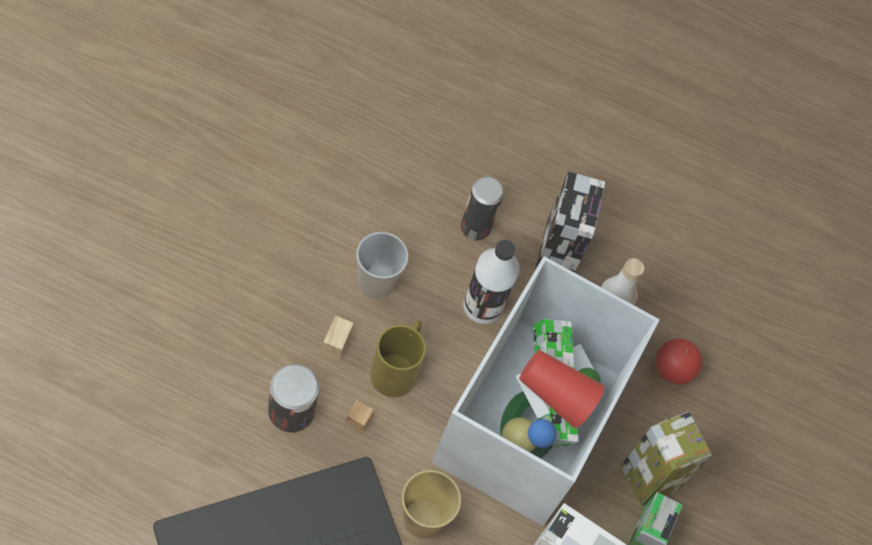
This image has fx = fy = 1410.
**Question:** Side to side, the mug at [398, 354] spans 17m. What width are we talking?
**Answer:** I think there's been a mix-up: it looks like 0.08m, not 17m.

